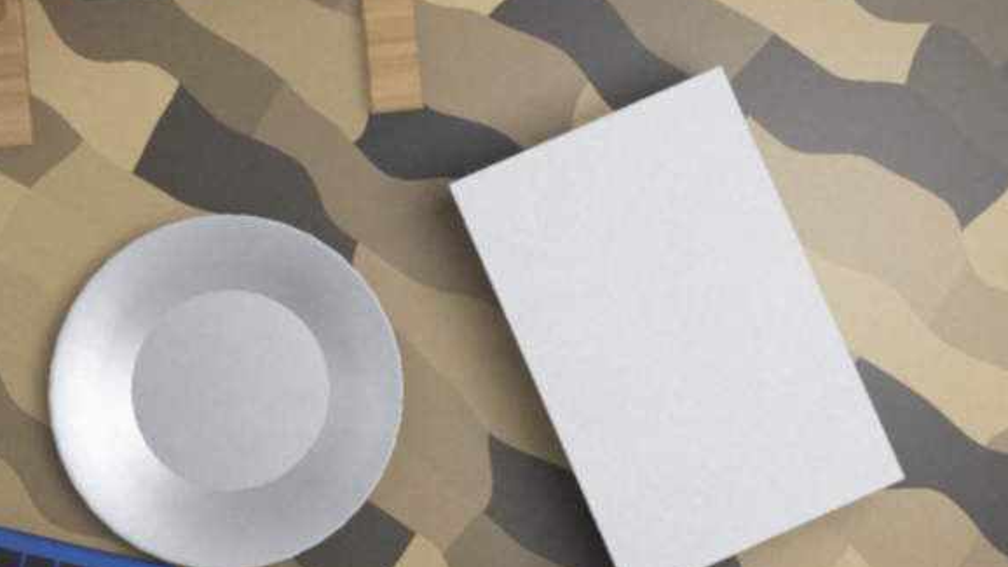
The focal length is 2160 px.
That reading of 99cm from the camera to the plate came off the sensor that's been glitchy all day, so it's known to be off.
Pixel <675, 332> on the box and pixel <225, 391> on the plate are 26.7cm apart.
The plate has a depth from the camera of 123.7cm.
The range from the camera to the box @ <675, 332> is 116cm.
